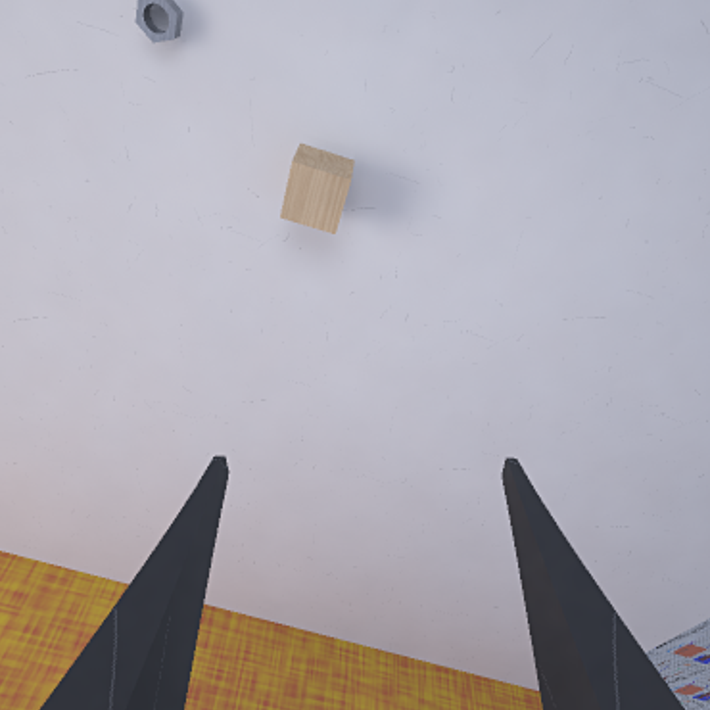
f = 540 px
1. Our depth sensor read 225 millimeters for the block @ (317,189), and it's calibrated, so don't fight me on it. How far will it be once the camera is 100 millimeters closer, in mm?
That comes to 125 millimeters.
